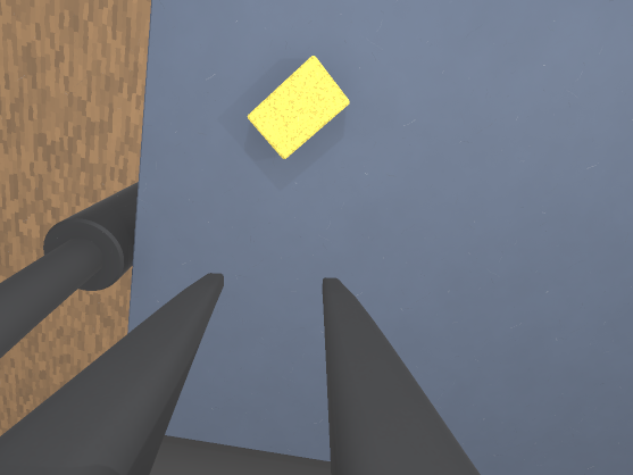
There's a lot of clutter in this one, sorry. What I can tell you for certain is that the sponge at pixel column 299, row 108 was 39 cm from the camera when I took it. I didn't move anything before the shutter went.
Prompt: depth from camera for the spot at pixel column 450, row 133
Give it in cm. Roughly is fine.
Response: 44 cm

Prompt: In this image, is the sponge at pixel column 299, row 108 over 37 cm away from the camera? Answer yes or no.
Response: yes

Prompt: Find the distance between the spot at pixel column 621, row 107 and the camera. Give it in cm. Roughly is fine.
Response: 43 cm

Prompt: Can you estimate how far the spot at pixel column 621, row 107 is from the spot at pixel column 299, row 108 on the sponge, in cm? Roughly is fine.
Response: 37 cm

